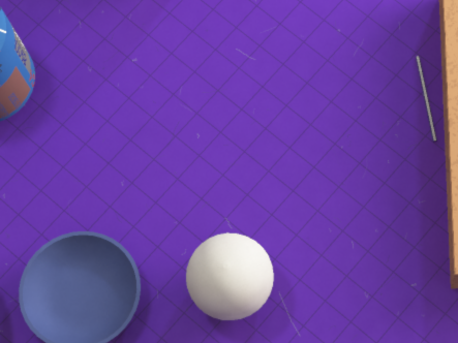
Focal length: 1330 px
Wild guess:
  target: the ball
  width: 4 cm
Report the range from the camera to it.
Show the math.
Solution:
Physical size ≈ 6.5 cm
Edge pixels: (186, 276), (273, 276)
Size in the image = 273 - 186 = 87 px
Distance from the camera = focal length × physical size / size in the image = 1330 × 6.5 / 87 = 99.4 cm
